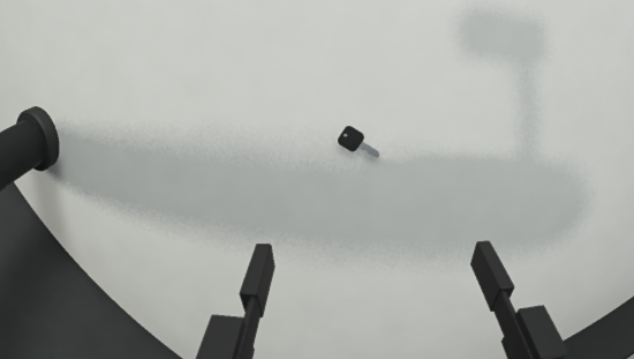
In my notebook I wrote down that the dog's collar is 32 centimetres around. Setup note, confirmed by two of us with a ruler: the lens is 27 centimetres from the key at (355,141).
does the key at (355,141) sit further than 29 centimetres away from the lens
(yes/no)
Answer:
No
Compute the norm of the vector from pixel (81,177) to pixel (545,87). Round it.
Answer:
51 centimetres
